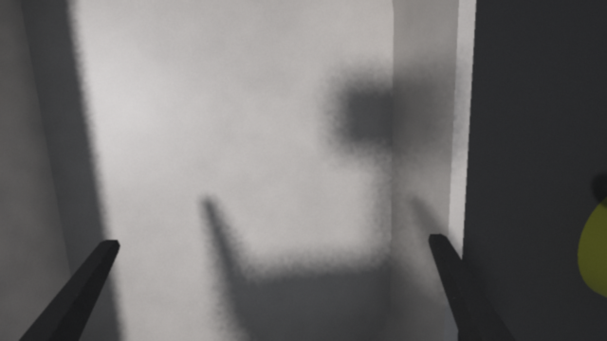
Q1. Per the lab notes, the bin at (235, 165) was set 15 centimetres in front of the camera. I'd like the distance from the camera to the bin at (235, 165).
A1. It's 15 centimetres away.

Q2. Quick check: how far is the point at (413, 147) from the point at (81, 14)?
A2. It comes to 14.2 centimetres.

